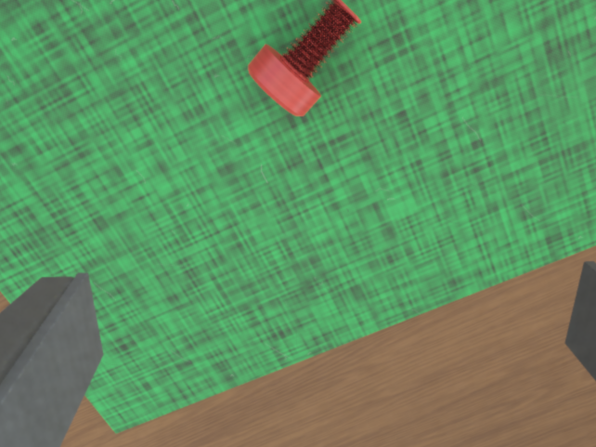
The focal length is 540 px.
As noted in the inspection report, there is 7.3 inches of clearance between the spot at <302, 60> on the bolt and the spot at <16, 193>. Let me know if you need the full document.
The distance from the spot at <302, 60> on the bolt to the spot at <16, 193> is 7.3 inches.
